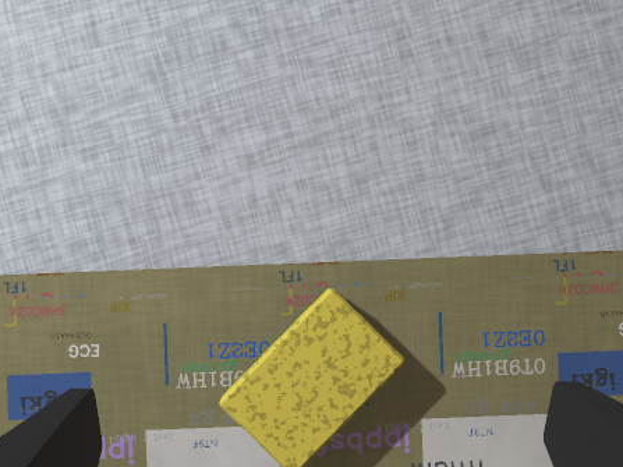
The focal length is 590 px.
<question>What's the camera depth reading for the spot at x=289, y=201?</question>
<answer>Around 38.7 centimeters.</answer>
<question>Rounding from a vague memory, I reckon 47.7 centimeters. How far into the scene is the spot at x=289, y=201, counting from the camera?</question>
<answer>Around 38.7 centimeters.</answer>
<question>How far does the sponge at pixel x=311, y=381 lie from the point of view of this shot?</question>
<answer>Around 35.6 centimeters.</answer>
